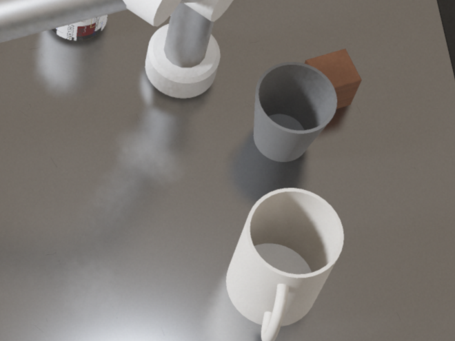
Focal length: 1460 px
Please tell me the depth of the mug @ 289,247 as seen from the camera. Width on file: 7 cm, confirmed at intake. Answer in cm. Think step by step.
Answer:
Physical size: about 7.0 cm (given)
Edge pixels: (238, 241), (322, 285)
Size in the image = sqrt((322 - 238)^2 + (285 - 241)^2) = 95 px
Distance = focal length * physical size / size in the image = 1460 * 7.0 / 95 = 107.6 cm
